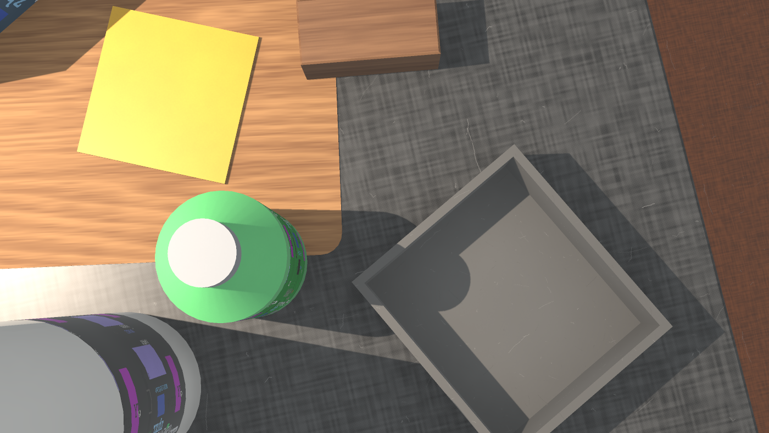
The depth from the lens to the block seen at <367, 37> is 52.6 centimeters.
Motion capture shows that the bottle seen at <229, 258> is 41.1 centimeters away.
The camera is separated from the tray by 54.8 centimeters.
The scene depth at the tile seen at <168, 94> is 56.1 centimeters.
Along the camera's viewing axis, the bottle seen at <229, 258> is 41.1 centimeters out.
